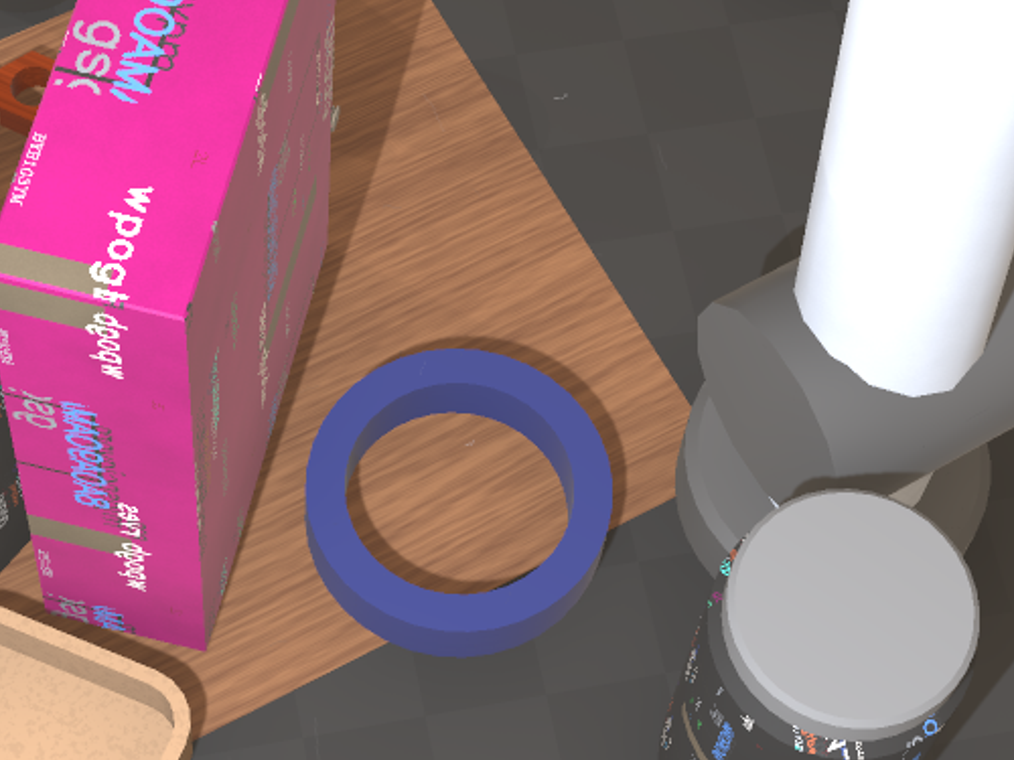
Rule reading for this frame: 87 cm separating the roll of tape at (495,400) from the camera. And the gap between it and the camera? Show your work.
Depth = 87.0 cm (your figure)
There's nothing to calculate: the depth is 87.0 cm.
